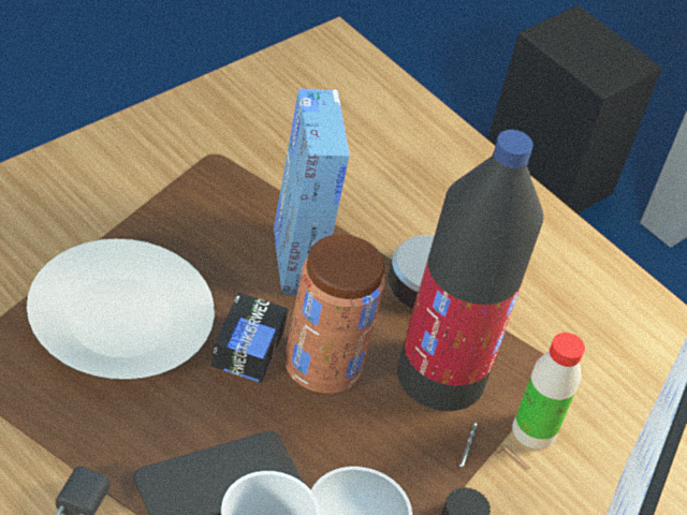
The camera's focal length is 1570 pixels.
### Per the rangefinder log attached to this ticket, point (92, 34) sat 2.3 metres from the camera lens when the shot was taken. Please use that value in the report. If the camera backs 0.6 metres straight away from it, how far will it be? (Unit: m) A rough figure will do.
2.9

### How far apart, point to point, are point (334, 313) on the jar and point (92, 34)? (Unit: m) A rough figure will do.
1.4

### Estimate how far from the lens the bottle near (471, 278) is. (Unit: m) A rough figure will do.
1

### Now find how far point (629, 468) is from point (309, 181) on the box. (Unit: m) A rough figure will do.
0.3

